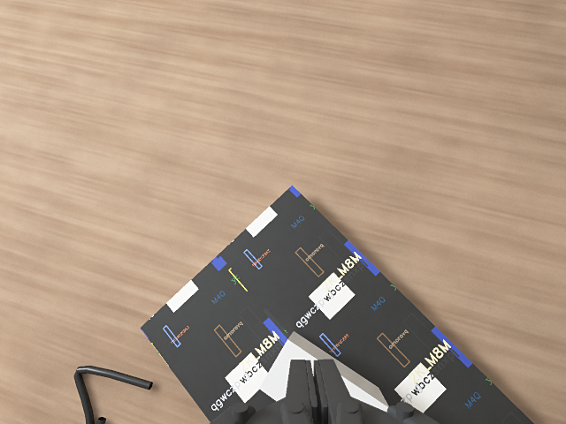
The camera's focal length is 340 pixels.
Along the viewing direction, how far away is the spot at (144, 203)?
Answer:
0.254 meters
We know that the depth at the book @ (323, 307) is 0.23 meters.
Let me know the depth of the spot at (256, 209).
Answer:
0.266 meters
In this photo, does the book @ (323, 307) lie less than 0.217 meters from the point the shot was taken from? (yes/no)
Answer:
no
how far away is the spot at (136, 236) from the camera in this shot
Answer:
0.273 meters
